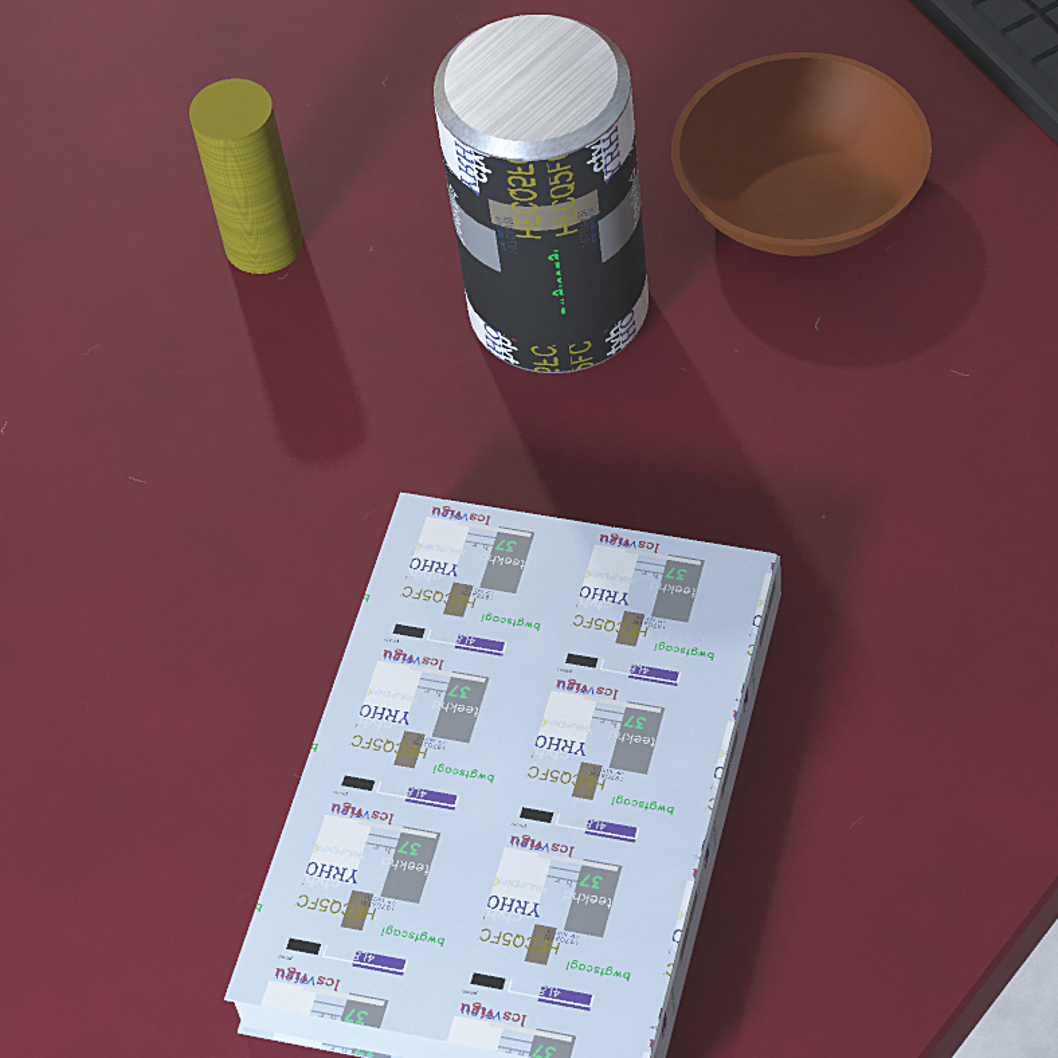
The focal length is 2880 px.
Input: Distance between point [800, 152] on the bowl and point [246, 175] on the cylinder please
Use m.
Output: 0.211 metres
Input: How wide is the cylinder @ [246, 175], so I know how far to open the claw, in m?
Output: 0.028 metres
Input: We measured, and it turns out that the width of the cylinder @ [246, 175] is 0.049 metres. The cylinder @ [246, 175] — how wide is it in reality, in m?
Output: 0.049 metres
